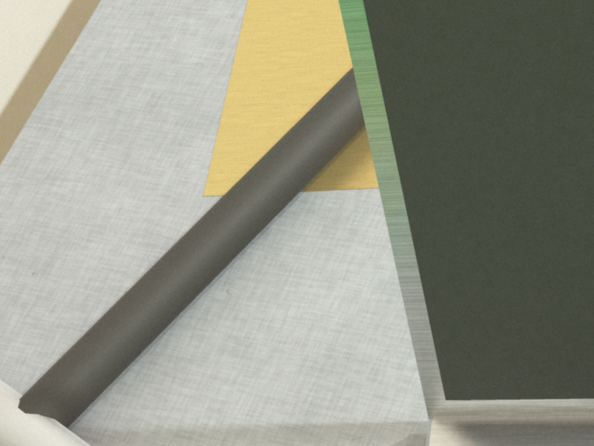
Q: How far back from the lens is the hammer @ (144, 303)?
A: approximately 823 millimetres
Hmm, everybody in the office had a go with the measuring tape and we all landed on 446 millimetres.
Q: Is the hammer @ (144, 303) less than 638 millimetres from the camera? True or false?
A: true
